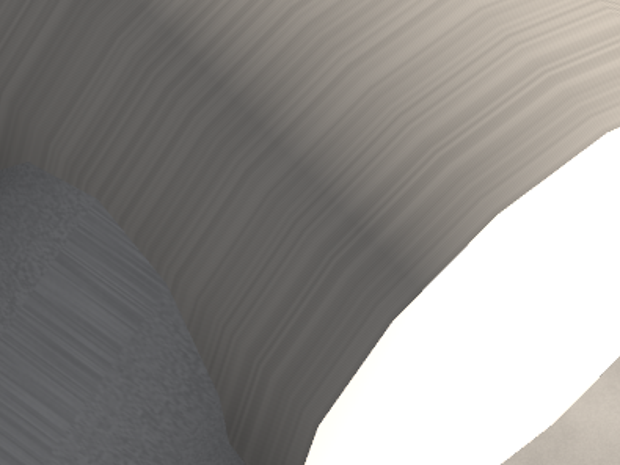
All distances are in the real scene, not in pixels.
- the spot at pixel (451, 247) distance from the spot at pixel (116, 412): 0.07 m.
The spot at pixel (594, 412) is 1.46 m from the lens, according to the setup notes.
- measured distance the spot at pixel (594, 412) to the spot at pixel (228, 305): 0.78 m.
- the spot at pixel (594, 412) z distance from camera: 1.46 m.
